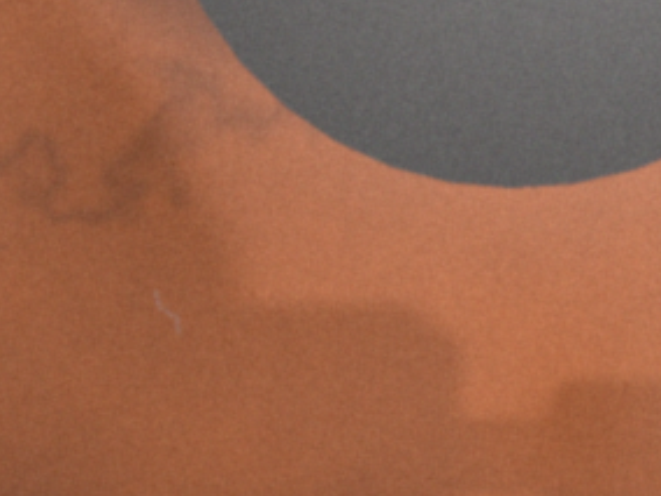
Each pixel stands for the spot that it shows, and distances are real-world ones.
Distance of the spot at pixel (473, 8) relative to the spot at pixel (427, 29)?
0.003 metres
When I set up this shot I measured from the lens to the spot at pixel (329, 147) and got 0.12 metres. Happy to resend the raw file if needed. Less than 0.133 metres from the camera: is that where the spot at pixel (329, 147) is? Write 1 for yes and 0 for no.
1
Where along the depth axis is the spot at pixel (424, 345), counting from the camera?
0.13 metres
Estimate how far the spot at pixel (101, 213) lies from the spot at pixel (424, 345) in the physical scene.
0.034 metres
